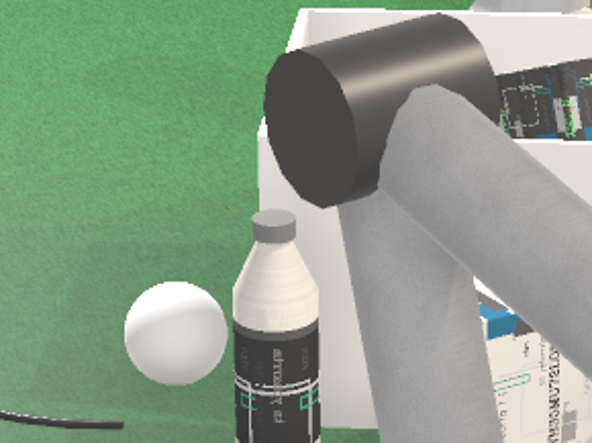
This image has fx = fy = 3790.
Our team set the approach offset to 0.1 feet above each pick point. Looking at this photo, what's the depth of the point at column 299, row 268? 8.4 feet.
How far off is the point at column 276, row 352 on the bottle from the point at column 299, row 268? 0.2 feet.
